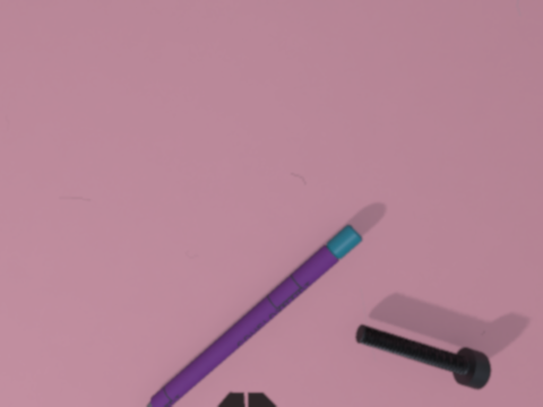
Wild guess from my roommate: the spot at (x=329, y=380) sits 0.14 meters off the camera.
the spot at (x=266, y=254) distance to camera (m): 0.179
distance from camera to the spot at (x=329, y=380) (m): 0.192
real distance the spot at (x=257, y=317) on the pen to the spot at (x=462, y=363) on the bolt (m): 0.084
